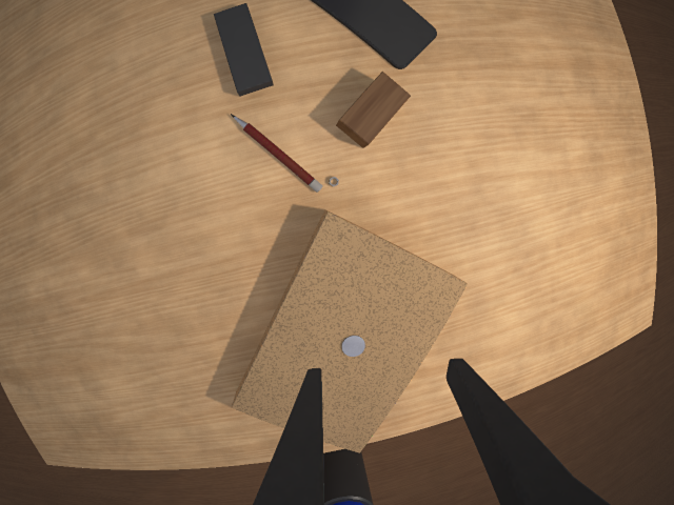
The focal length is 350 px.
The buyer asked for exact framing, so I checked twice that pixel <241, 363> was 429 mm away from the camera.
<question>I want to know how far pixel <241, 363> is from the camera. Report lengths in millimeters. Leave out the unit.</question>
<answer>429</answer>
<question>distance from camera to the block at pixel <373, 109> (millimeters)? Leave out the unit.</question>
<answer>353</answer>
